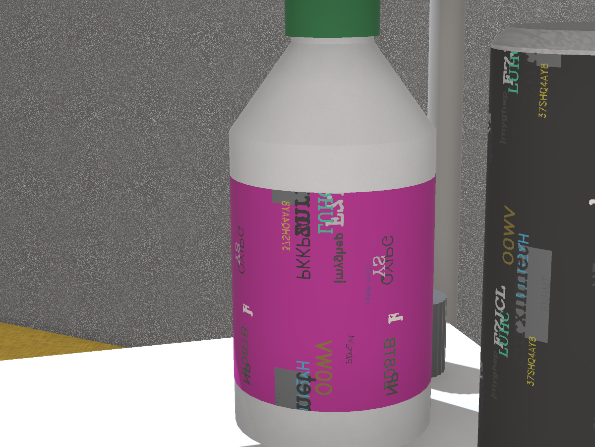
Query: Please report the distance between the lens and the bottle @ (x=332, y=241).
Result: 318 millimeters
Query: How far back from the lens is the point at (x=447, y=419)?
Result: 362 millimeters
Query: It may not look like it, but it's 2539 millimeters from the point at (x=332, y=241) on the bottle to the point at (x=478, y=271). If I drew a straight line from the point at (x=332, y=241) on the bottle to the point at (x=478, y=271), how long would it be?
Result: 2539 millimeters
